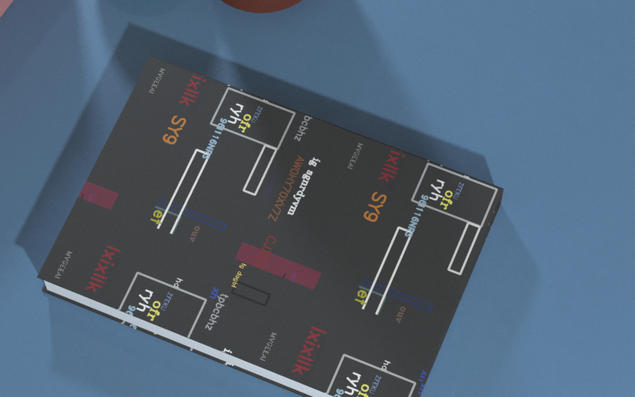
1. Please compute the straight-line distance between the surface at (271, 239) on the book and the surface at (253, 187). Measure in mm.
29 mm
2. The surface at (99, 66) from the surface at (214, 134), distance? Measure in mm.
81 mm
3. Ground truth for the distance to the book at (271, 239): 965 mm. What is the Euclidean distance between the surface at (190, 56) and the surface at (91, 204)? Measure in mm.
105 mm
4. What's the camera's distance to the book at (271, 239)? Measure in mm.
965 mm
